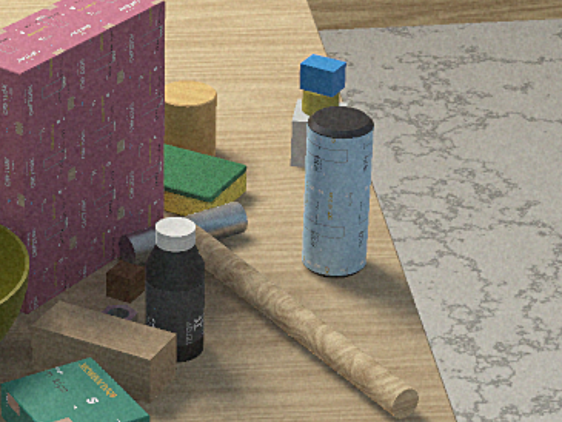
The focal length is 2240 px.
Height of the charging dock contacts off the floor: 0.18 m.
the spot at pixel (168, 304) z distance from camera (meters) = 1.68
